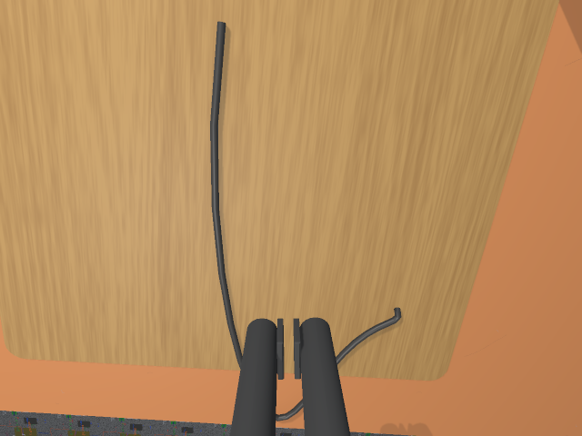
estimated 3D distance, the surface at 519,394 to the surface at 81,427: 156.9 centimetres
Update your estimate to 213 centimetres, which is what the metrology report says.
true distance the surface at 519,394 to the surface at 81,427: 213 centimetres
